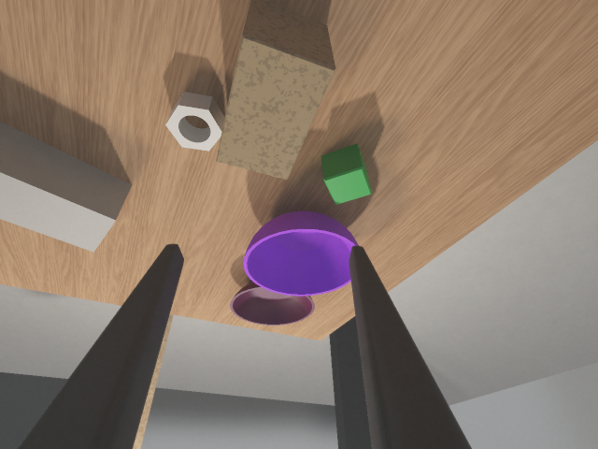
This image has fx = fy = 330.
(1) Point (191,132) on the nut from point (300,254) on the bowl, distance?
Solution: Approx. 16.8 cm
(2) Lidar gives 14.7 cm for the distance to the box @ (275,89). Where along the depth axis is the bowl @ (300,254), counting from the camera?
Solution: Approx. 32.2 cm
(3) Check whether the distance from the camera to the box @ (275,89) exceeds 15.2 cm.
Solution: No
